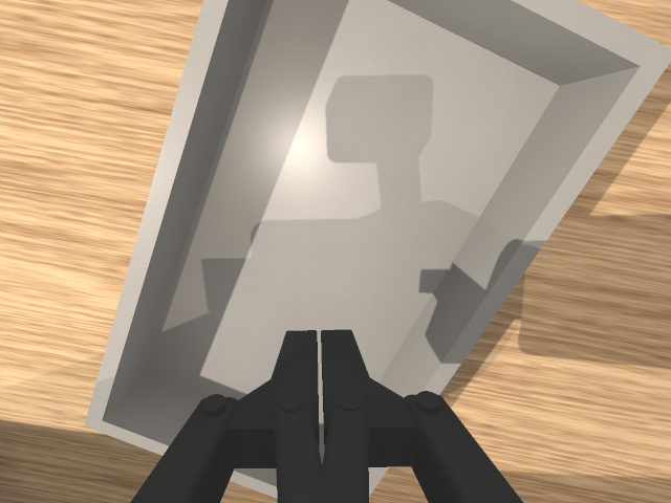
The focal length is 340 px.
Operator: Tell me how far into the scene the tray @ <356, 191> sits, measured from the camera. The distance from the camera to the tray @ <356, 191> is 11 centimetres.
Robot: 11 centimetres
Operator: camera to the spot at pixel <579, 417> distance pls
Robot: 14.1 centimetres
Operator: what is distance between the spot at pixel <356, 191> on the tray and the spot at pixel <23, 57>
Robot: 11 centimetres
